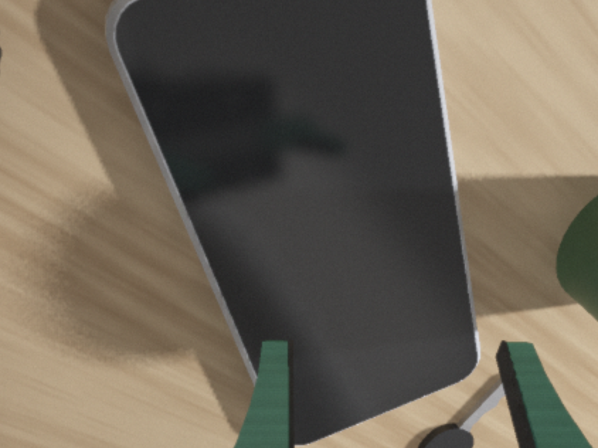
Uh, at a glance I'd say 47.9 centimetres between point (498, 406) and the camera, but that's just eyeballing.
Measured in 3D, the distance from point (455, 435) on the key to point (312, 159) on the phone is 14 centimetres.
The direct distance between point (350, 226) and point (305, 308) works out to 2.9 centimetres.
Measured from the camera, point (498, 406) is 26.6 centimetres away.
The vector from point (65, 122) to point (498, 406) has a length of 19.3 centimetres.
